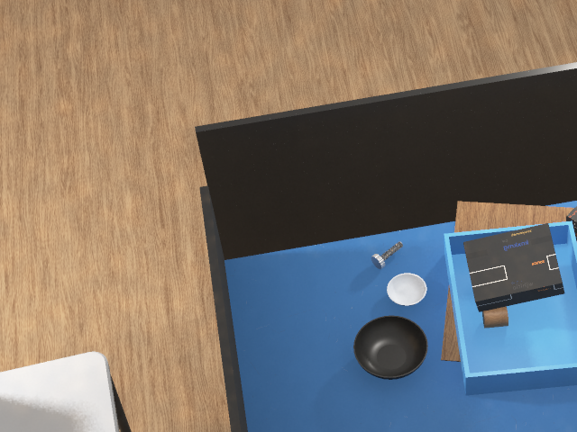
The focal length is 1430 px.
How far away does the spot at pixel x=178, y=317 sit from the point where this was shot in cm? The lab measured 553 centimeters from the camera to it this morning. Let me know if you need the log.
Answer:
553 centimeters
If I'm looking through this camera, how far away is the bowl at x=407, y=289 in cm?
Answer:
roughly 446 centimeters
